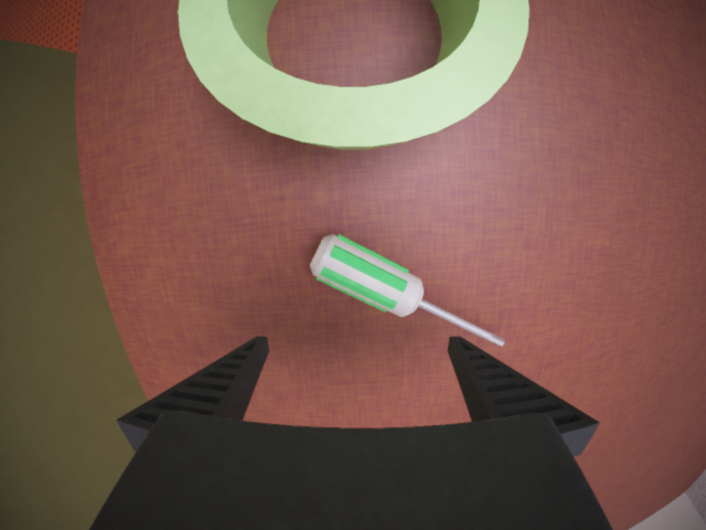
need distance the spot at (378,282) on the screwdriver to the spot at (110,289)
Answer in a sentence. The direct distance between the spot at (378,282) on the screwdriver and the spot at (110,289) works out to 15.8 centimetres.
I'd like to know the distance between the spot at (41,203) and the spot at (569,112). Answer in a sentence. The vector from the spot at (41,203) to the spot at (569,112) has a length of 64.7 centimetres.
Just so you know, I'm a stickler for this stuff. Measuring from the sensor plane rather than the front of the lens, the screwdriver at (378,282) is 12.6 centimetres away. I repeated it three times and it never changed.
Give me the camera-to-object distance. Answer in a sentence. Seen from the camera, the screwdriver at (378,282) lies at a depth of 12.6 centimetres.
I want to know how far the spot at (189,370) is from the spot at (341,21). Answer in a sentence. The 3D distance between the spot at (189,370) and the spot at (341,21) comes to 20.2 centimetres.
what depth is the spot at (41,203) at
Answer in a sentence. The spot at (41,203) has a depth from the camera of 32.8 centimetres.
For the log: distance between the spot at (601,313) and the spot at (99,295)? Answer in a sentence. The distance from the spot at (601,313) to the spot at (99,295) is 72.5 centimetres.
